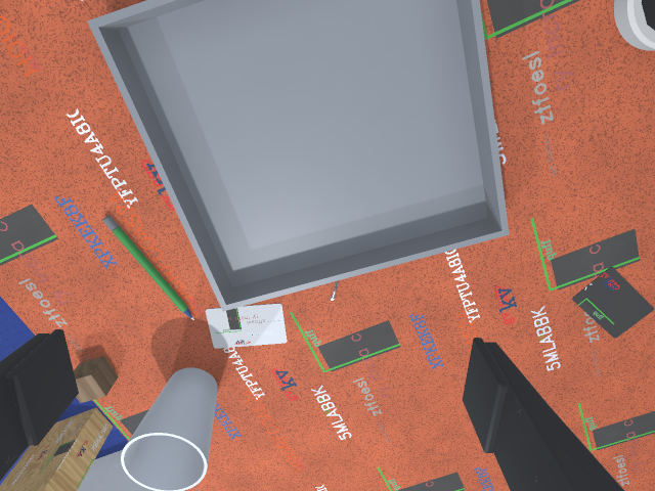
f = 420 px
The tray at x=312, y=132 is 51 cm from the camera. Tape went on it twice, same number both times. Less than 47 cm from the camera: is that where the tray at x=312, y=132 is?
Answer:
no
